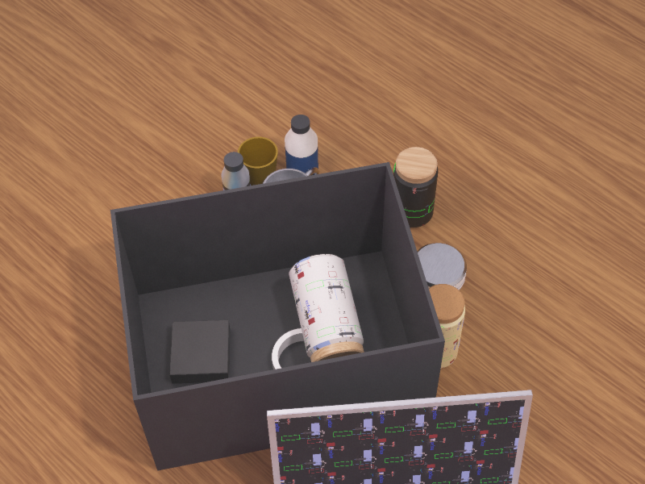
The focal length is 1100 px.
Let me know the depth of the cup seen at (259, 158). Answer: approximately 6 ft
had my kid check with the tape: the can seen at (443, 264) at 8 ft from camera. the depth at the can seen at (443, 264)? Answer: 8 ft
